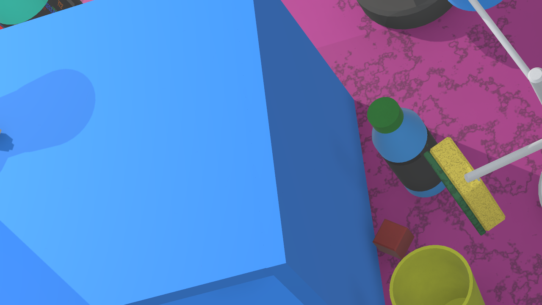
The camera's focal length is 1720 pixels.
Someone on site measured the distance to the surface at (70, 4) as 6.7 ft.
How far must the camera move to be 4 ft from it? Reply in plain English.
That would be 2.7 ft.
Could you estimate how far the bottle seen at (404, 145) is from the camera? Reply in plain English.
Depth: 5.9 ft.
